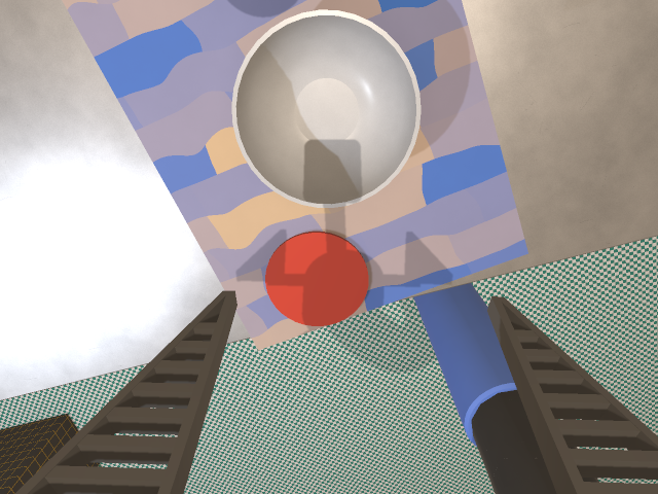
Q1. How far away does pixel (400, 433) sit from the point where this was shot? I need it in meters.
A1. 1.269

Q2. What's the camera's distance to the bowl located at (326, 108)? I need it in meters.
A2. 0.325

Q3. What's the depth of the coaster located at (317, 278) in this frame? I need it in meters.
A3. 0.377

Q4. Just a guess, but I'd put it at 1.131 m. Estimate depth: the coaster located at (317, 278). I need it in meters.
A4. 0.377

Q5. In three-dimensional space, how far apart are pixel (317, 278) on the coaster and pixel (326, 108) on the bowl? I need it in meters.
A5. 0.144

